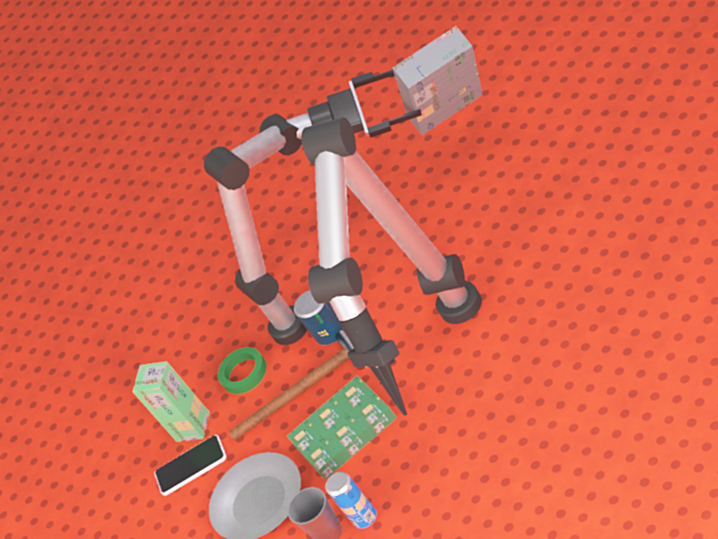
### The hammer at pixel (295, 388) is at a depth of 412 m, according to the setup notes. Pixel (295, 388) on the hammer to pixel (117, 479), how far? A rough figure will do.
The distance is about 45 cm.

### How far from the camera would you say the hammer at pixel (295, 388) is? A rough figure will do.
That 412 m doesn't fit this picture. I'd estimate 412 cm.

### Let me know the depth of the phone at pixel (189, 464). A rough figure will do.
The camera is 414 cm from the phone at pixel (189, 464).

